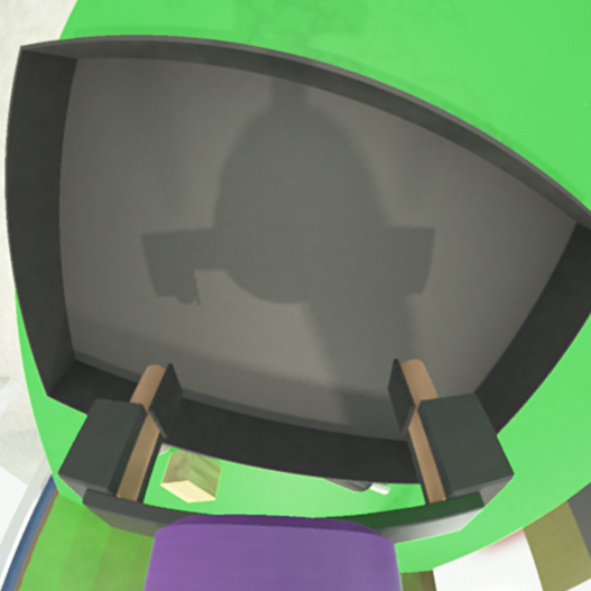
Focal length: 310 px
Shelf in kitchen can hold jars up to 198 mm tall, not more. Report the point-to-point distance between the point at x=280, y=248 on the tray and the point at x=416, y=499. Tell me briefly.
343 mm or so.
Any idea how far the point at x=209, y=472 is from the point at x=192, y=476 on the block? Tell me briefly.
approx 23 mm
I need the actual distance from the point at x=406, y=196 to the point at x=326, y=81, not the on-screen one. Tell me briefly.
67 mm or so.
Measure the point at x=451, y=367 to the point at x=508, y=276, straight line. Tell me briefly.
Close to 72 mm.
